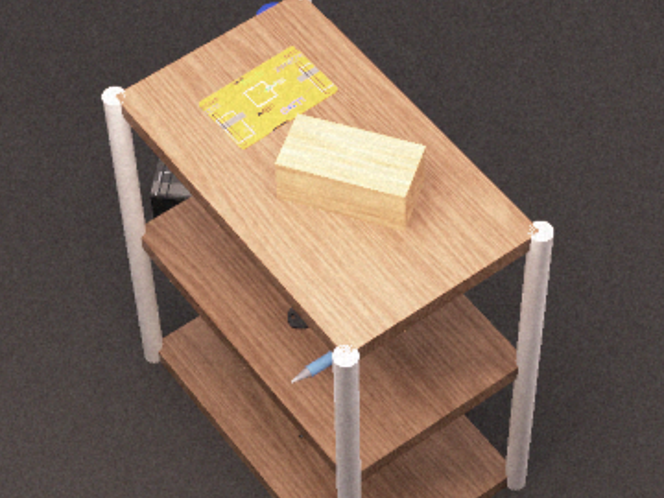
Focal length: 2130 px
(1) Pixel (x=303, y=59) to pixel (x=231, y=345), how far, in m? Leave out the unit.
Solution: 0.22
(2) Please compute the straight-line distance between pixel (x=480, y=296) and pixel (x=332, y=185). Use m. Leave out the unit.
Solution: 0.42
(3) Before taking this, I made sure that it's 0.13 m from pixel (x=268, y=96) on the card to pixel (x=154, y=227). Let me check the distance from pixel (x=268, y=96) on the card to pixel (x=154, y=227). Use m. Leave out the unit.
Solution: 0.13
